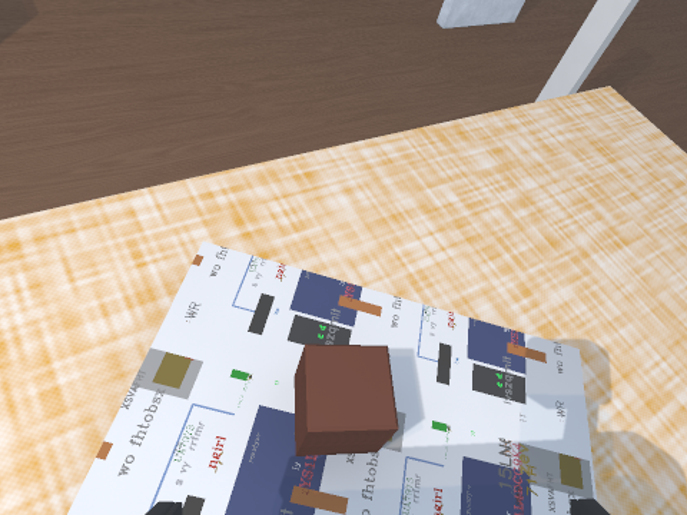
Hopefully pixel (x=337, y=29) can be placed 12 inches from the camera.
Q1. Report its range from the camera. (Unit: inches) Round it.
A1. 72

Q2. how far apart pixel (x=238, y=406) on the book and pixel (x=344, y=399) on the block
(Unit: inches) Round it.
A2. 2

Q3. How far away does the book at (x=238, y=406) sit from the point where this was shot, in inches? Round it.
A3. 8

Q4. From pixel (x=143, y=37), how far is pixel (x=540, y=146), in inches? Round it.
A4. 59

